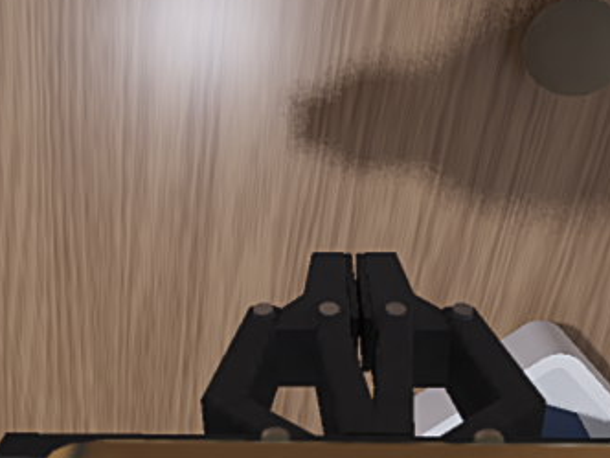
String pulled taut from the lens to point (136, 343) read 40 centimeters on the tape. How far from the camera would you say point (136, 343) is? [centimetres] 40
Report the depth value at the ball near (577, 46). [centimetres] 25.8
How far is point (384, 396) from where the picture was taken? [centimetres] 13.8
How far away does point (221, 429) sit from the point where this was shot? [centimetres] 14
